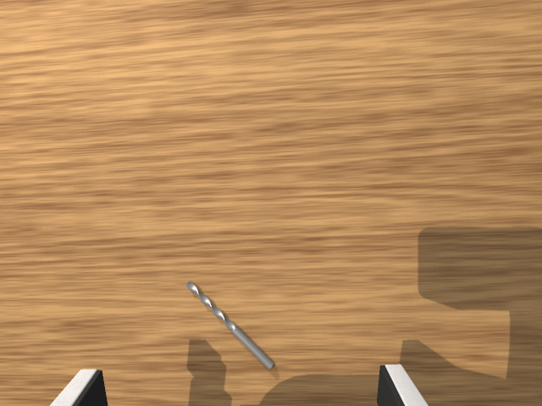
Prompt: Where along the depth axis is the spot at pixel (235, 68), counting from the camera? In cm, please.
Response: About 15.9 centimeters.

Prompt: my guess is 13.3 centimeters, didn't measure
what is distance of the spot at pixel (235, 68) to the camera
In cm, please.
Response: That's 15.9 centimeters.

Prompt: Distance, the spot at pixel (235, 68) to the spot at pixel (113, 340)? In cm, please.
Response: My estimate is 16.1 centimeters.

